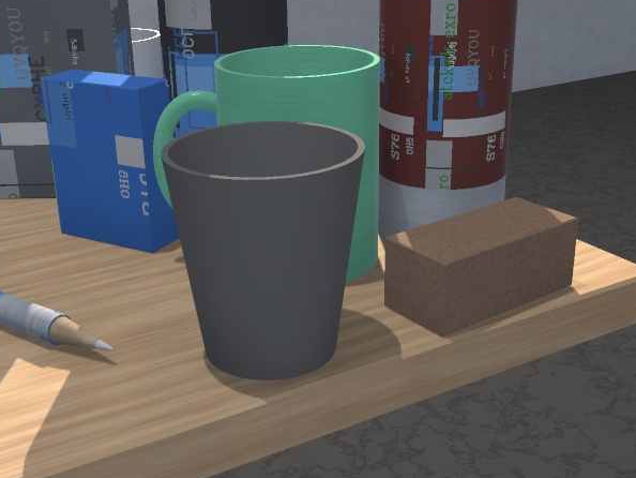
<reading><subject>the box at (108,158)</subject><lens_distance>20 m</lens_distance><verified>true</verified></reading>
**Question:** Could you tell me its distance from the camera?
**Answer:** 20 m can't be right. It looks like about 20.5 inches.

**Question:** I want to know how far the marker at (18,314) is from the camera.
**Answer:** 17 inches.

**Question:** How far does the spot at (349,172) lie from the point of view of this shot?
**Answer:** 14.5 inches.

